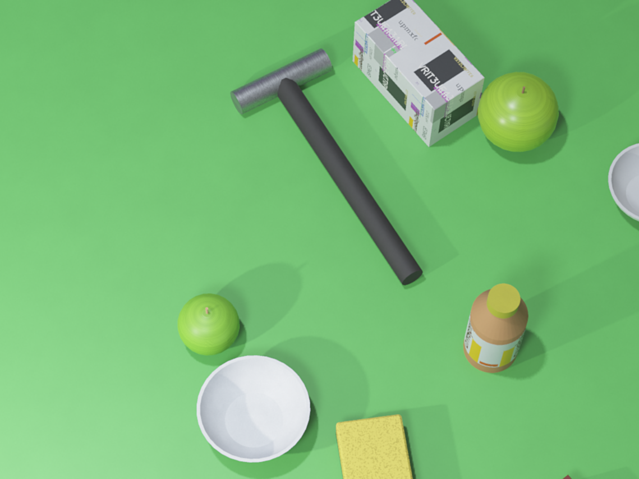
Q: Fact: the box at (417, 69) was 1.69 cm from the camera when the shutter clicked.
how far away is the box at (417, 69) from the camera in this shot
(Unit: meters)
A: It looks closer to 1.69 metres, so I'd double-check that 1.69 cm.
